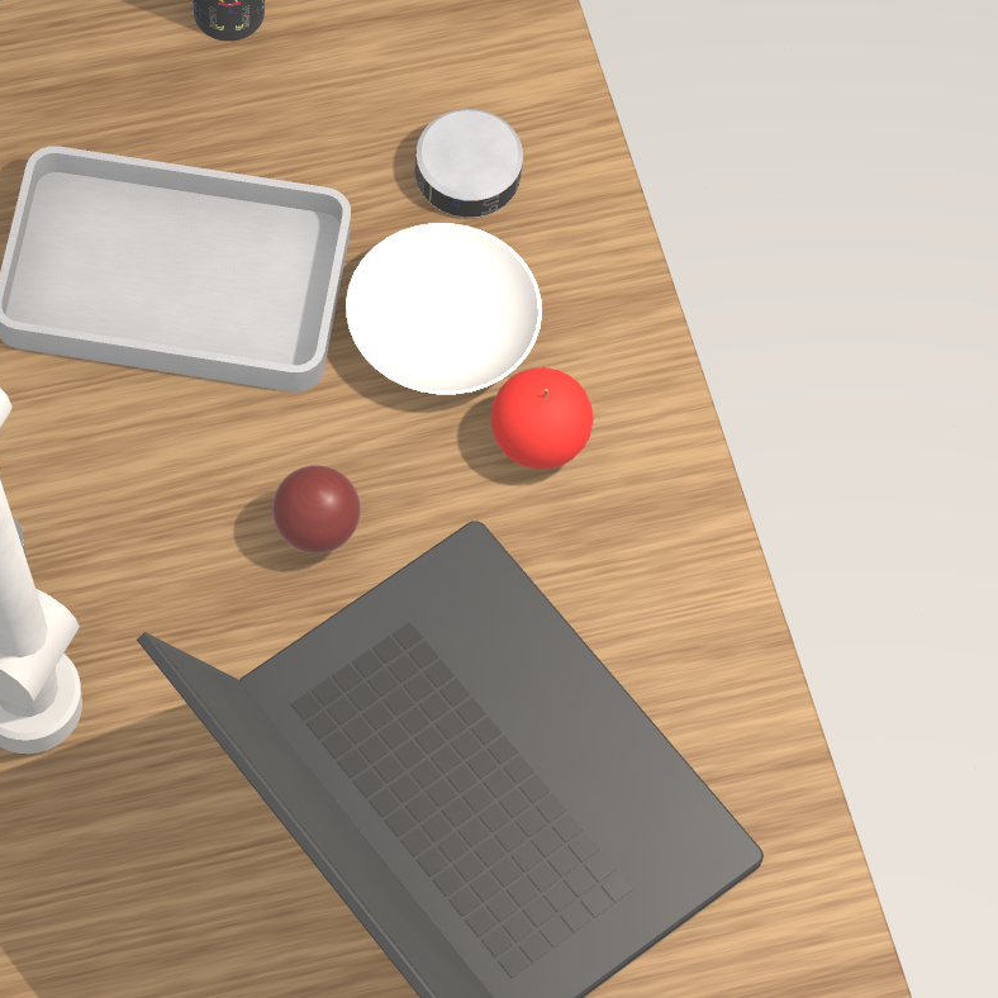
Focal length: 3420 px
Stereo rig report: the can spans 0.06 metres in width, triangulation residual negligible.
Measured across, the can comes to 0.06 metres.
